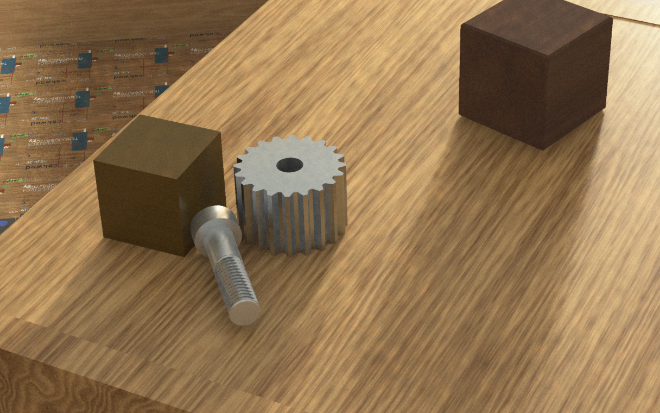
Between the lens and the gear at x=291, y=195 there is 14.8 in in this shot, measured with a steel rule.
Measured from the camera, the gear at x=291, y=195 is 14.8 in away.
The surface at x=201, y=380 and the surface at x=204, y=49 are 85.3 in apart.
